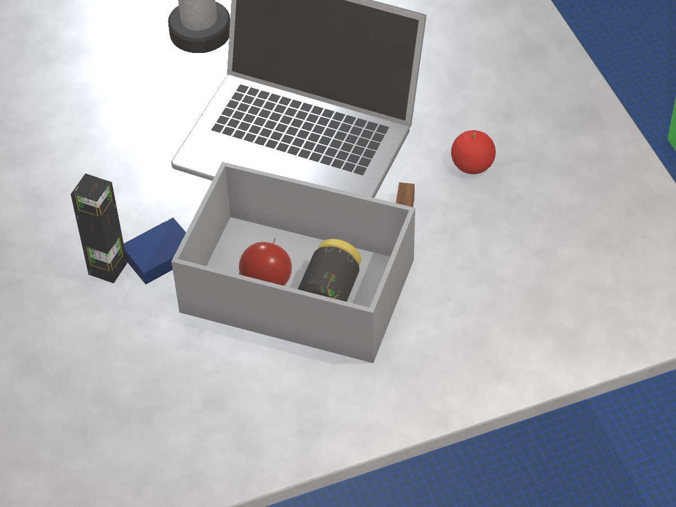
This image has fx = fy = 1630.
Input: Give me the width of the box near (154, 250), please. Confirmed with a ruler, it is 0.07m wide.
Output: 0.07m
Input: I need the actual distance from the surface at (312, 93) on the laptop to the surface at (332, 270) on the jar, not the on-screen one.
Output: 0.32m
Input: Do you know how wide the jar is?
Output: 0.06m
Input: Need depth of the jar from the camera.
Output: 1.83m
